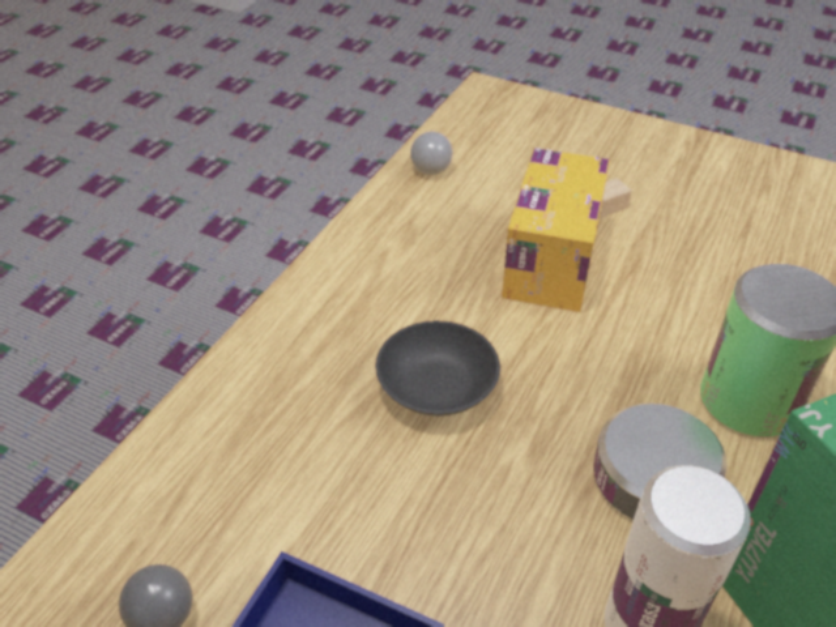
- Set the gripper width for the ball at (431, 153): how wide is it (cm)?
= 4.1
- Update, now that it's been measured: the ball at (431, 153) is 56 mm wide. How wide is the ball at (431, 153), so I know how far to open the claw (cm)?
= 5.6
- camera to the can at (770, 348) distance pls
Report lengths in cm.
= 77.2
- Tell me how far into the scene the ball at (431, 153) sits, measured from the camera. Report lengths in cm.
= 113.9
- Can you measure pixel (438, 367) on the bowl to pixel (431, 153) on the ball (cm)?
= 35
